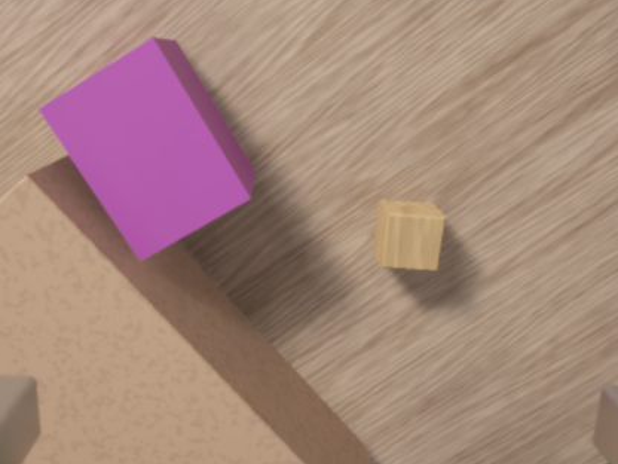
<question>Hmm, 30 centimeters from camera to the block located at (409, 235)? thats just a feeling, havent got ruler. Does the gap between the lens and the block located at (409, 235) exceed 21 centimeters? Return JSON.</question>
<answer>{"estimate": true}</answer>
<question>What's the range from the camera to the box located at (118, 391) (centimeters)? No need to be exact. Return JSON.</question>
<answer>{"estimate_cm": 22}</answer>
